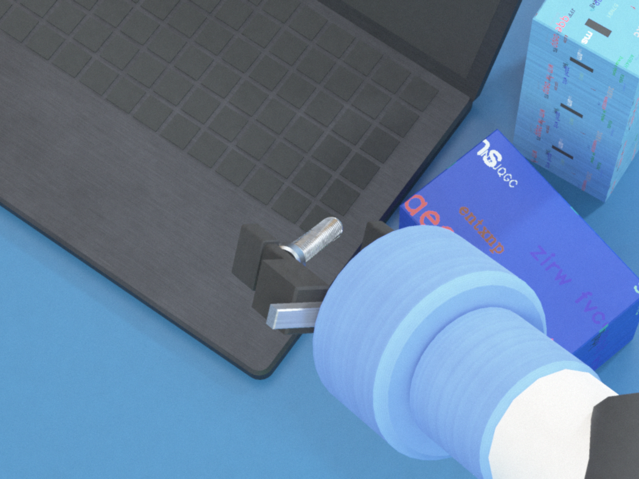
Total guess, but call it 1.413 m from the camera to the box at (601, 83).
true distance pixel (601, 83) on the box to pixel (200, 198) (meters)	0.242
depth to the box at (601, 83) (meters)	1.073
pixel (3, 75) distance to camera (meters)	1.218
